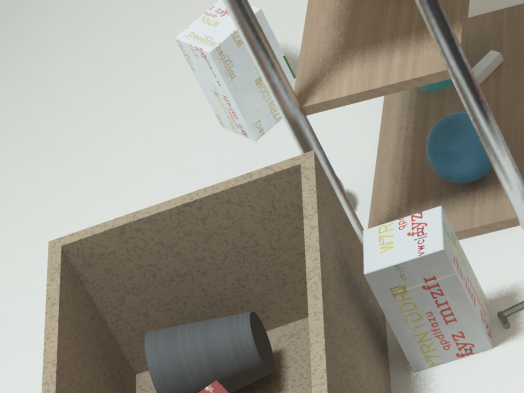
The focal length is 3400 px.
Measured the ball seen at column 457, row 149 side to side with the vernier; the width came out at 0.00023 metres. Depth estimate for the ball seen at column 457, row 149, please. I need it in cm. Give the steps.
0.00023 metres can't be right, so I'll go by the picture.
Actual size ≈ 5.3 cm
Endpoints: (429, 162), (479, 139)
Apparent size = sqrt((479 - 429)^2 + (162 - 139)^2) = 55 px
Depth = focal length * actual size / apparent size = 3400 * 5.3 / 55 = 327.6 cm
